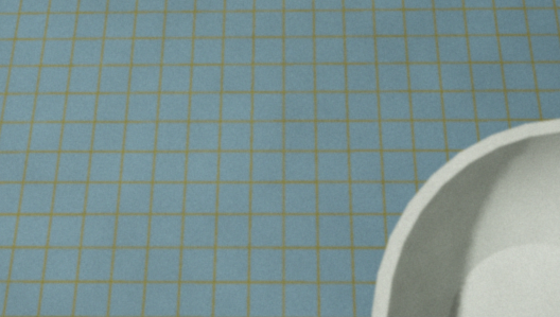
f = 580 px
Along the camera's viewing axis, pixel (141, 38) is 0.183 m out.
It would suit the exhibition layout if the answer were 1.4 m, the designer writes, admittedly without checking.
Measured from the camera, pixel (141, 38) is 0.183 m away.
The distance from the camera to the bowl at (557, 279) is 0.153 m.
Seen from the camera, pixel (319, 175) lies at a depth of 0.168 m.
